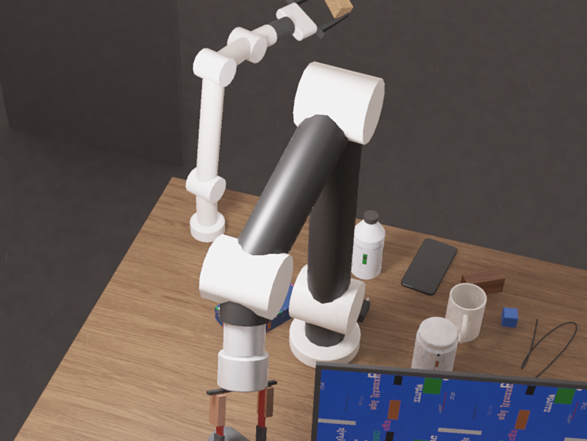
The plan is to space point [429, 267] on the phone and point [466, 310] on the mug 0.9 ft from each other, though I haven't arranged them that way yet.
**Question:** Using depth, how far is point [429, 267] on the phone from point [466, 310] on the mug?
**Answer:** That's roughly 0.7 ft.

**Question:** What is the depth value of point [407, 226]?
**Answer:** Point [407, 226] sits about 11.2 ft away.

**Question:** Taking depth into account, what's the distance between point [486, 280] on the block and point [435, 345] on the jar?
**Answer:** About 1 ft, straight-line.

